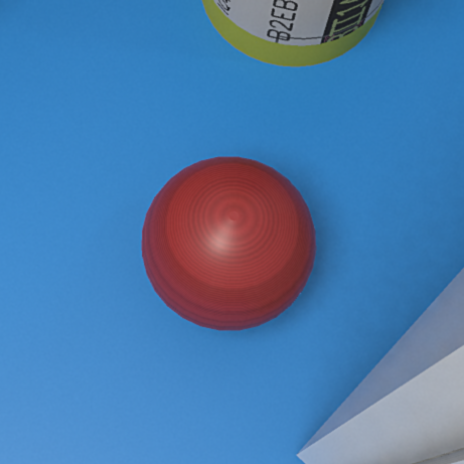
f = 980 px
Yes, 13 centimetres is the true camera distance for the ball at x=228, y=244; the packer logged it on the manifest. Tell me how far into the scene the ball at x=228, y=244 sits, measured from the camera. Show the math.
Distance ≈ 13.0 cm (your figure)
There's nothing to calculate: the depth is 13.0 cm.
